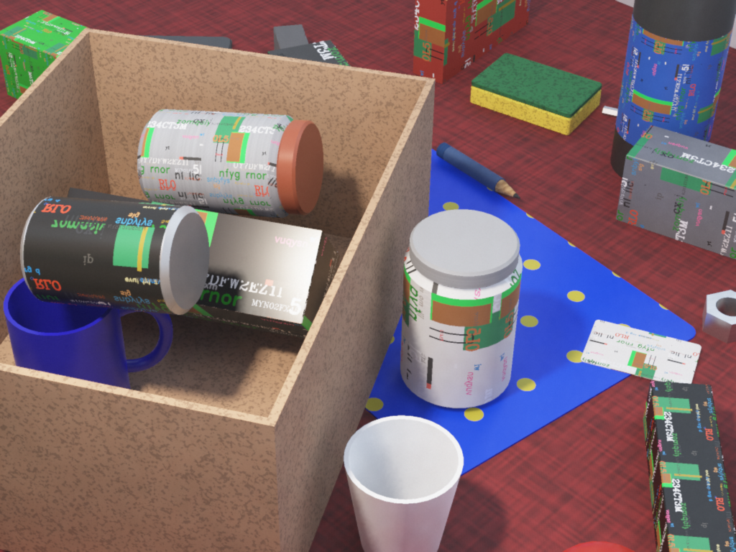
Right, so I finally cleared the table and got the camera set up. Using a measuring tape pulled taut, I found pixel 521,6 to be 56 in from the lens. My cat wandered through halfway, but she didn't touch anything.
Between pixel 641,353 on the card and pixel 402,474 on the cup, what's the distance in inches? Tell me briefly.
Straight line: 10 in.
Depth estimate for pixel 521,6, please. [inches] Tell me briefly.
56 in from the camera.
